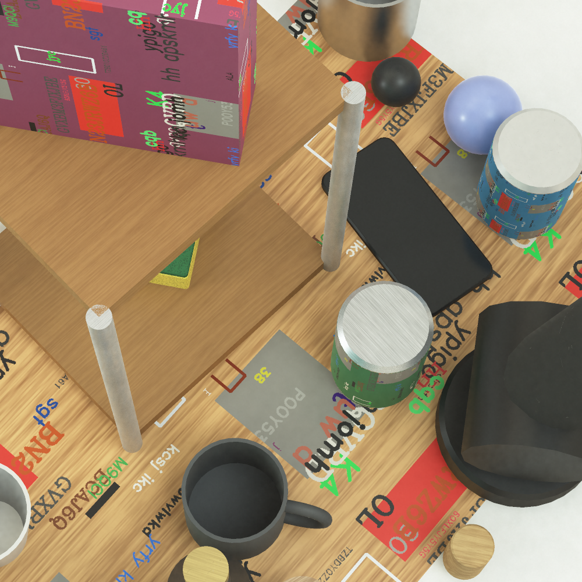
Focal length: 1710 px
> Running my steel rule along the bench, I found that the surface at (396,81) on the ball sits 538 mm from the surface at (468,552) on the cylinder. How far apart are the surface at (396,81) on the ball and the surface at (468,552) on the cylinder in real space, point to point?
That's given as 538 mm.
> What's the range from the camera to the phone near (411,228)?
1908 mm.
